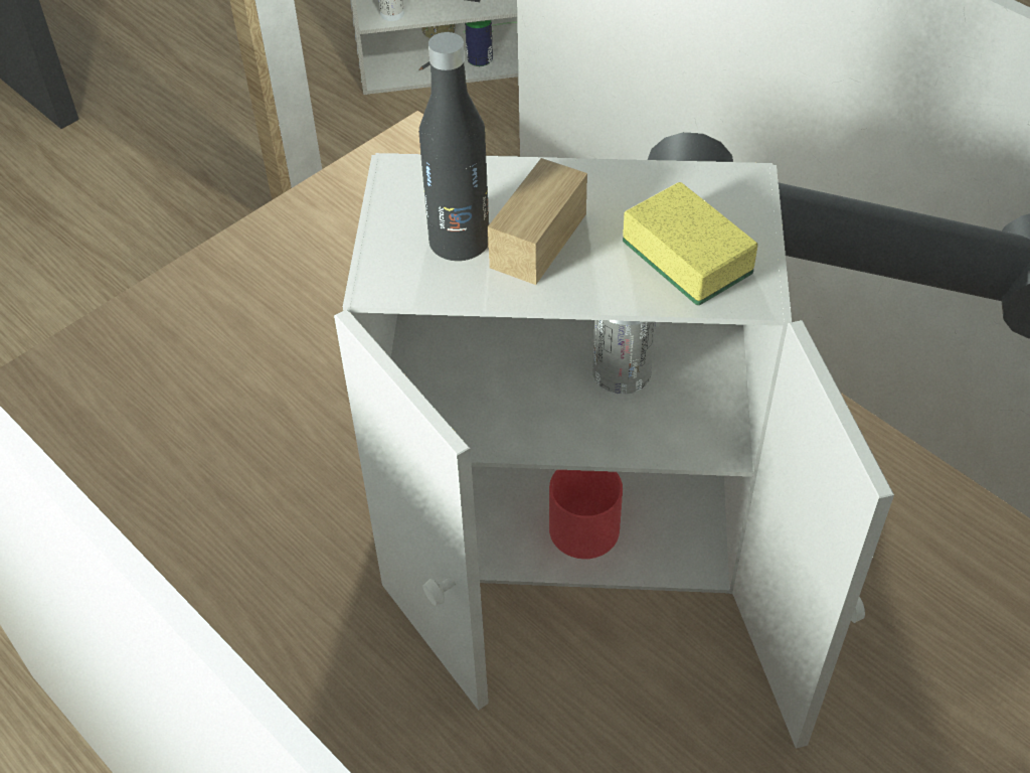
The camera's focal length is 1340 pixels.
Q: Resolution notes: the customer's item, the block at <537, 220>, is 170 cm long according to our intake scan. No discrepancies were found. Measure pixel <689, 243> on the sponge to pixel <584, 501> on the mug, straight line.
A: 52.4 cm
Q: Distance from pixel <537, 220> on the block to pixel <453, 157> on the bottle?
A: 10.7 cm
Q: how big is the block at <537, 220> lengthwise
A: About 12.3 cm, going by the photo. Is 170 cm a typo?
